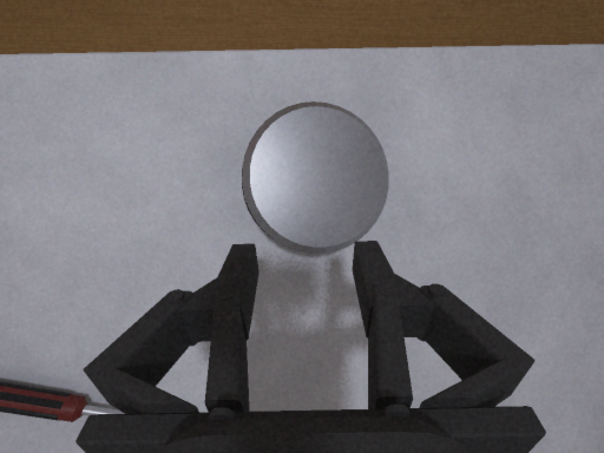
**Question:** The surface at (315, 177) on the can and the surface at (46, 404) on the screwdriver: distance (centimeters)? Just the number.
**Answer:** 19

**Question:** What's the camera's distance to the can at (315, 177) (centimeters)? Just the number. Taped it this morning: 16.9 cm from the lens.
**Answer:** 16.9

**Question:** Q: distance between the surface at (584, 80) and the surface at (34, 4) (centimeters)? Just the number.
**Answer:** 138.8

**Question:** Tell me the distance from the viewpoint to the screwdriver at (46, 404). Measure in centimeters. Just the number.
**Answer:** 16.7

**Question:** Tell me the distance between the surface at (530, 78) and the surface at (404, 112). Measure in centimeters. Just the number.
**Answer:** 10.9

